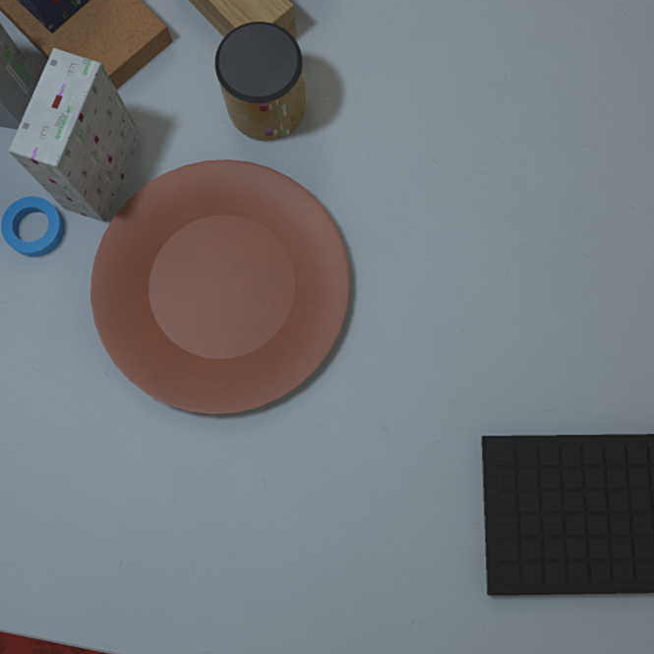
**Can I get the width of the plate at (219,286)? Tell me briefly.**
Width-wise, the plate at (219,286) comes in at 22.6 cm.

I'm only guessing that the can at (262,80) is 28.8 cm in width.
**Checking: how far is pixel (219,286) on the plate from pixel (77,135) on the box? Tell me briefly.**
Straight-line distance, pixel (219,286) on the plate to pixel (77,135) on the box: 20.4 cm.

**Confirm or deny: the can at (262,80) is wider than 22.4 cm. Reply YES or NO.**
NO.

